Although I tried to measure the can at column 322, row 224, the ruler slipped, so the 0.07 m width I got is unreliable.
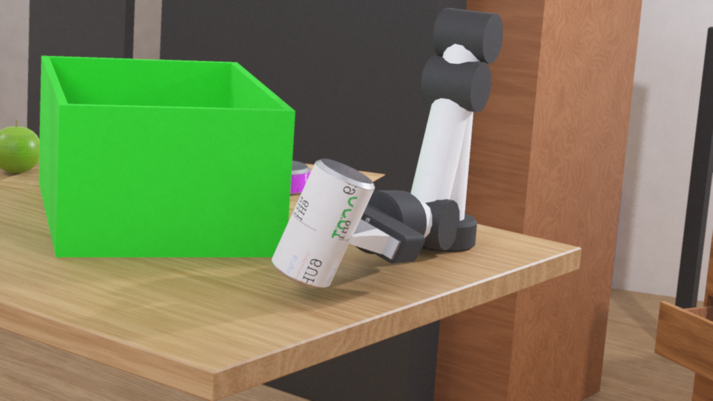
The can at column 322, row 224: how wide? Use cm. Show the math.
Distance from the camera ≈ 154.5 cm
Edges: (294, 211), (350, 237)
Apparent size = √((350 - 294)² + (237 - 211)²) = 62 px
Focal length ≈ 1520 px
Physical size = distance from the camera · apparent size / focal length = 154.5 · 62 / 1520 = 6.3 cm
